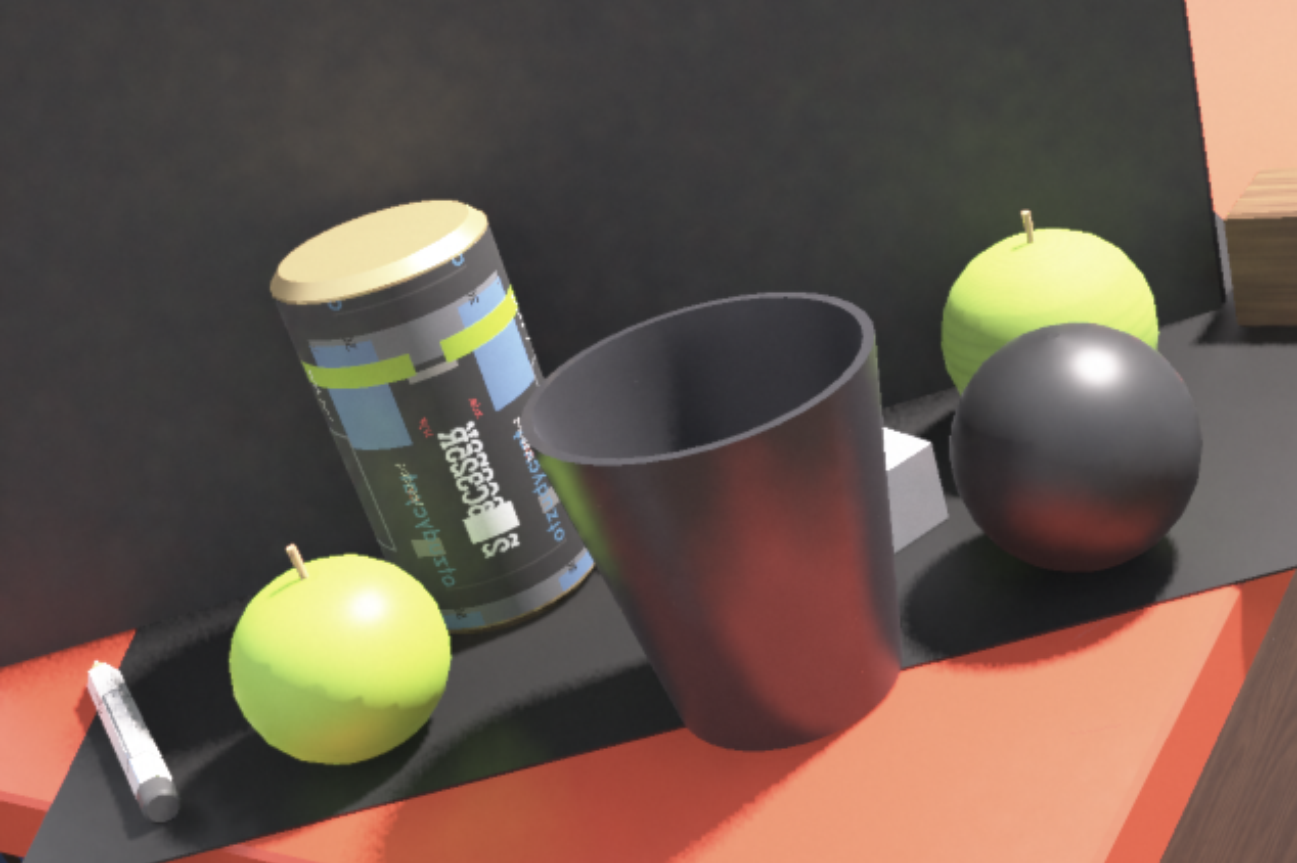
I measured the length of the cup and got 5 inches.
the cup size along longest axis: 5 inches
